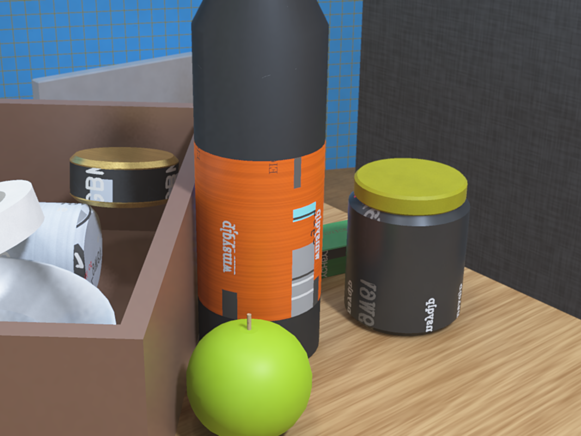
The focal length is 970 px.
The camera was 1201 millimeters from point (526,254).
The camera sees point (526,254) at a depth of 1201 millimeters.
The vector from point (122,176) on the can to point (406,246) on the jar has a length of 218 millimeters.
